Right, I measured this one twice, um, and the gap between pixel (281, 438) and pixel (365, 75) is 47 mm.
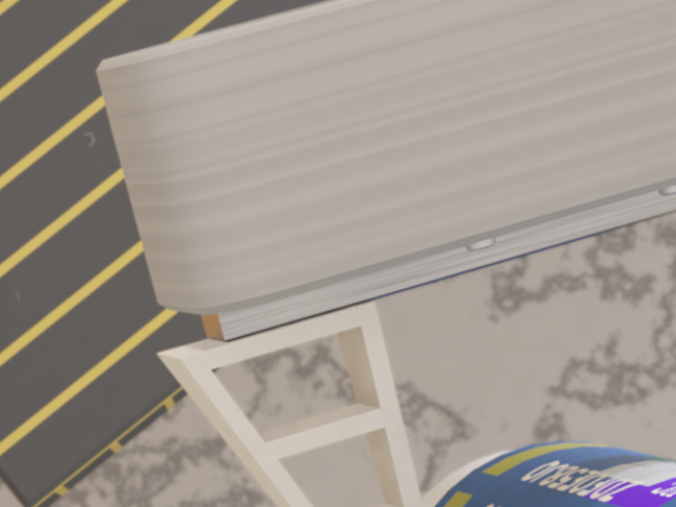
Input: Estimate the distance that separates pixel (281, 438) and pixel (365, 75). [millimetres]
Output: 47 mm
